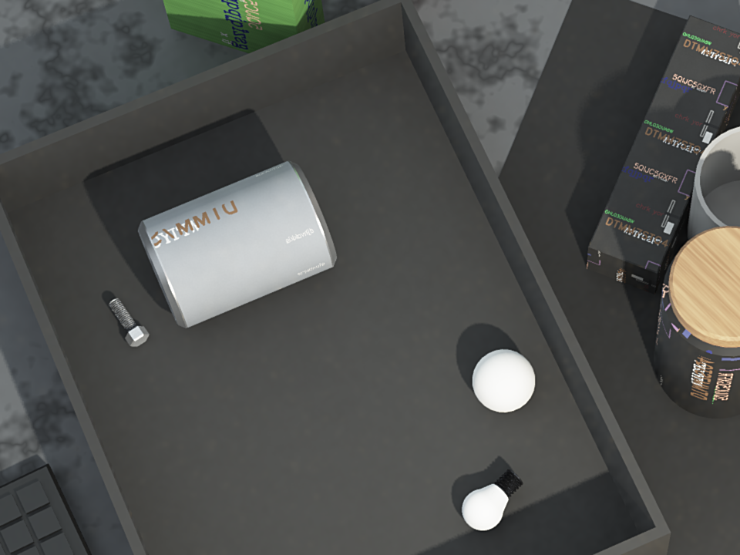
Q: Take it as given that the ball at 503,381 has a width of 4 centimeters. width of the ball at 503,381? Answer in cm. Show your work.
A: Physical size = 4.0 cm (from the question)
Answer: 4.0 cm
